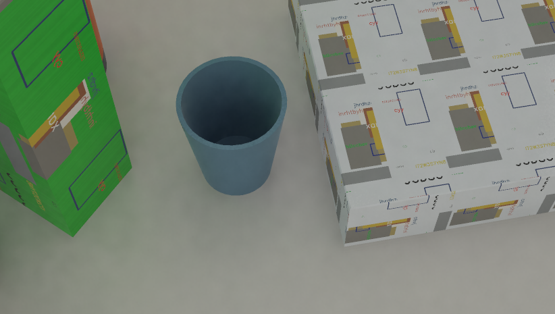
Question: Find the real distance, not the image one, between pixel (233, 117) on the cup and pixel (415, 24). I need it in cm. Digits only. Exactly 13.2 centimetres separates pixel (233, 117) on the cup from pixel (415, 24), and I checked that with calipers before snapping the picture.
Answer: 13.2

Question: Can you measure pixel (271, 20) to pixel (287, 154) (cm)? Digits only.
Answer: 11.1

